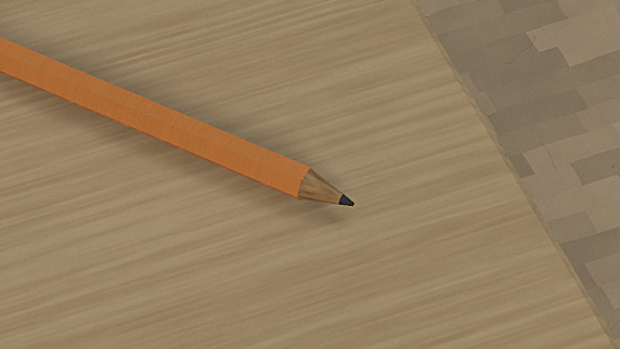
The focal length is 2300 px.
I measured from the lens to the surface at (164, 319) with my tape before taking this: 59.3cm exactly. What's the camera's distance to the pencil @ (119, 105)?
The distance between the lens and the pencil @ (119, 105) is 62.9cm.
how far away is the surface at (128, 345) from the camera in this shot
The range from the camera to the surface at (128, 345) is 58.8cm.
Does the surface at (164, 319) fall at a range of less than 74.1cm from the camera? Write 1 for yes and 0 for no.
1
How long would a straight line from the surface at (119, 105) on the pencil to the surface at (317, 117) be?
Measured in 3D, the distance from the surface at (119, 105) on the pencil to the surface at (317, 117) is 5.5cm.
